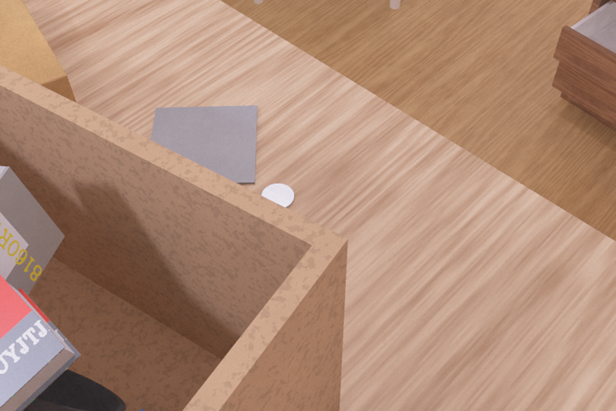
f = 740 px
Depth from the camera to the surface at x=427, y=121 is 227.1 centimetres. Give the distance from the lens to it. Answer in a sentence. The depth at the surface at x=427, y=121 is 227.1 centimetres.
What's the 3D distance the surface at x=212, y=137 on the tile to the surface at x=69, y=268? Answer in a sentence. The straight-line distance between the surface at x=212, y=137 on the tile and the surface at x=69, y=268 is 19.1 centimetres.
